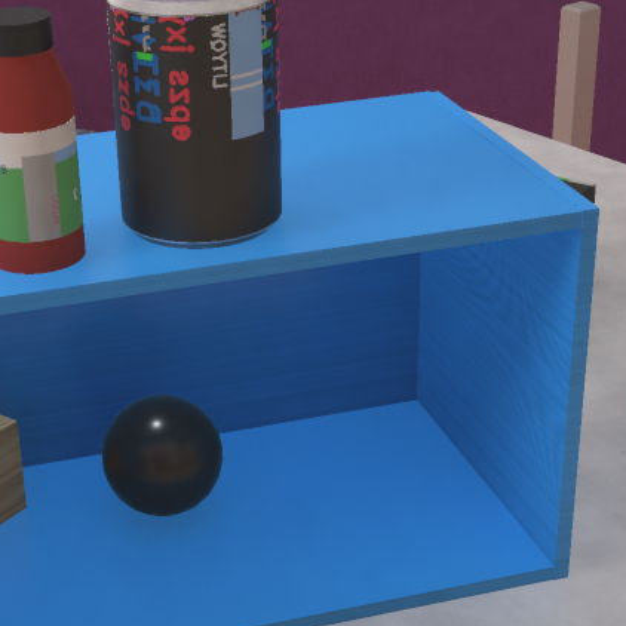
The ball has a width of 2.5 inches.
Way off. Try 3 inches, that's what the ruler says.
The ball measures 3 inches across.
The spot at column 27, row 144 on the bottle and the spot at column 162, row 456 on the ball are 10.7 inches apart.
